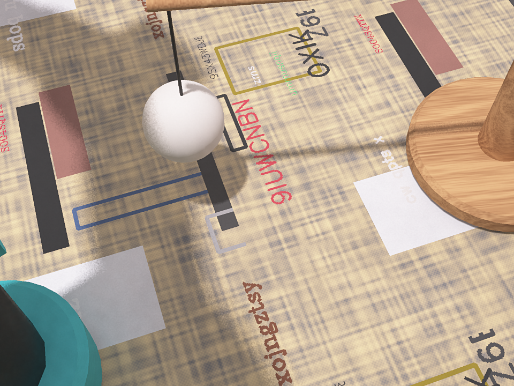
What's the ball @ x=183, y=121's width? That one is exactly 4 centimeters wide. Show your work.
Real span = 4.0 cm (from the question)
Answer: 4.0 cm
